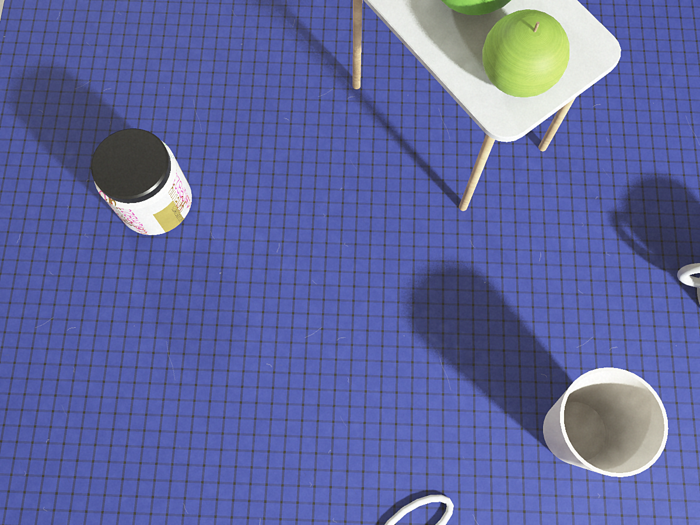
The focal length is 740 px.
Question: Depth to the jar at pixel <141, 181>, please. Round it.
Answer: About 28 in

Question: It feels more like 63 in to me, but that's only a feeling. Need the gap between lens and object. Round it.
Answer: About 28 in

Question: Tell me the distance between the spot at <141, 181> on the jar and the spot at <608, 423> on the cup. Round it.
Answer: About 20 in

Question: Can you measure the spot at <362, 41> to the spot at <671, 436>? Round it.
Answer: About 22 in

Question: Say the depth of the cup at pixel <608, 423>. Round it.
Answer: About 29 in

